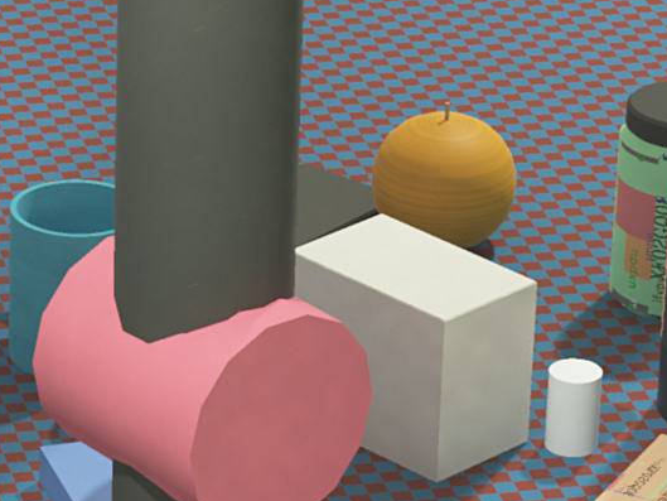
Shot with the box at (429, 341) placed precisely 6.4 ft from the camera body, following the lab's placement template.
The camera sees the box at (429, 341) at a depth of 6.4 ft.
